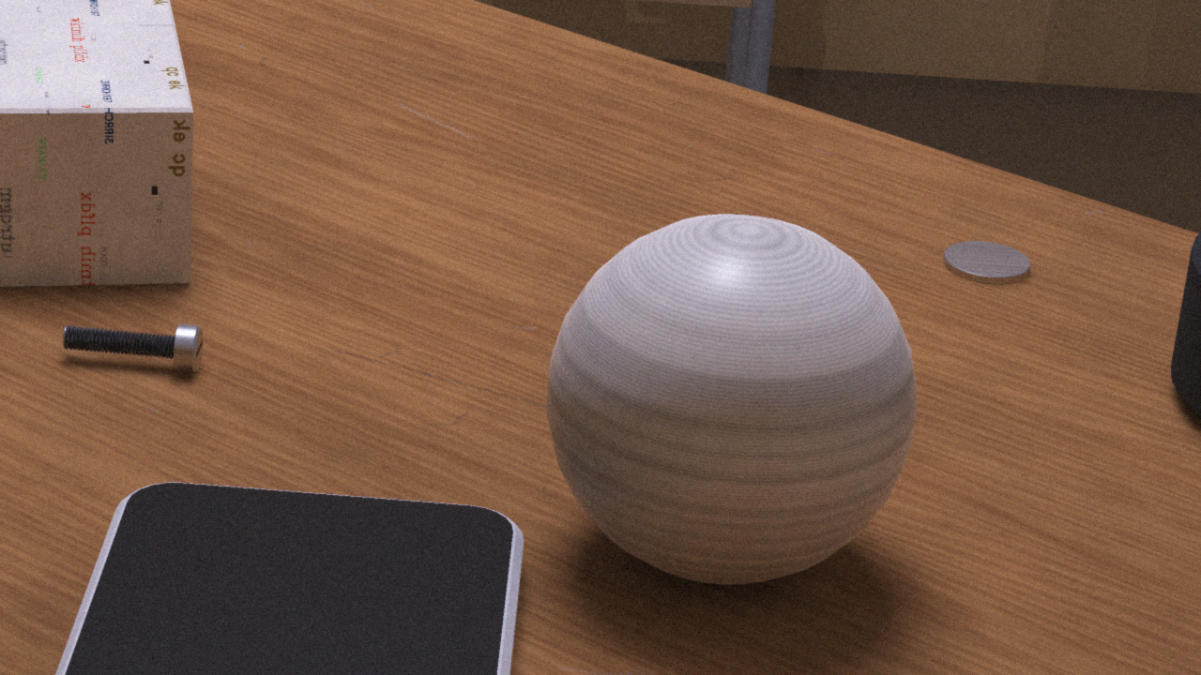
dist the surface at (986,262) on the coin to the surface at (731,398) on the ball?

184 mm

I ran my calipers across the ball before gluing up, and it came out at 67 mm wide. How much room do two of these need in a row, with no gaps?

134 mm

